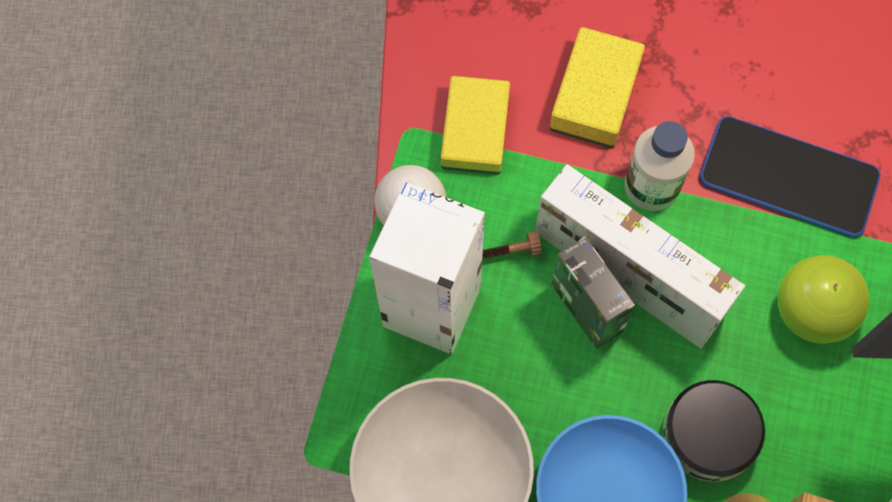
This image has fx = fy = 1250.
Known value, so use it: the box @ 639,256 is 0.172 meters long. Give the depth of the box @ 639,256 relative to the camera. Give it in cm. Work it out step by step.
True span ≈ 17.2 cm (from the question)
Edges: (544, 192), (723, 317)
Span in the image = √((723 - 544)² + (317 - 192)²) = 218 px
Depth = focal length × true span / span in the image = 1250 × 17.2 / 218 = 98.6 cm
